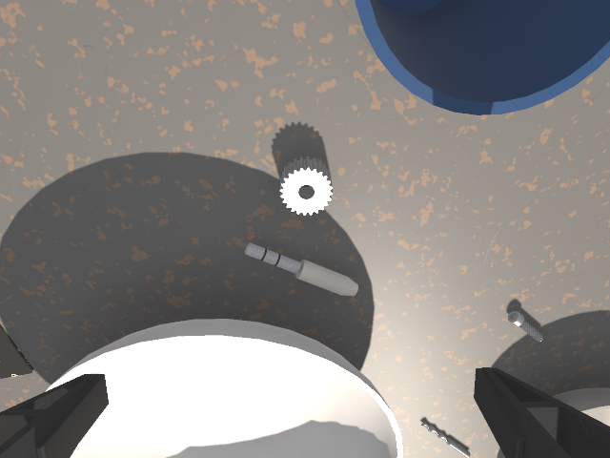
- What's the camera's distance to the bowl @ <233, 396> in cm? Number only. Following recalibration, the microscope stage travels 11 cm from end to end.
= 28.5
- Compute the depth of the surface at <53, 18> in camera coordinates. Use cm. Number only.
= 17.8
